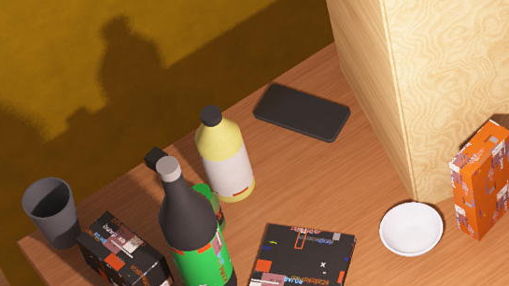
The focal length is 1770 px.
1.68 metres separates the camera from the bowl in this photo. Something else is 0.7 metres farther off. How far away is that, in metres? 2.38 metres
